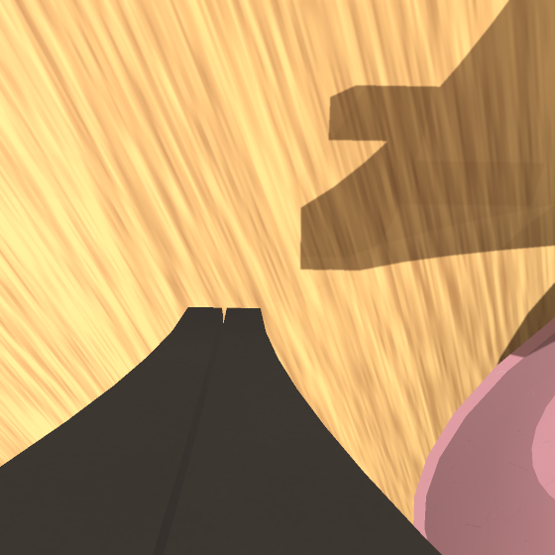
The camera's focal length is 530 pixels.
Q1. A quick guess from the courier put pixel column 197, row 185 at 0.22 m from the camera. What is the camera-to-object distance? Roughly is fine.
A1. About 0.11 m

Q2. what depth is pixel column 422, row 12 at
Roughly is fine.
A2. About 0.09 m

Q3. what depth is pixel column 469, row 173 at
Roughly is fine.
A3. About 0.11 m

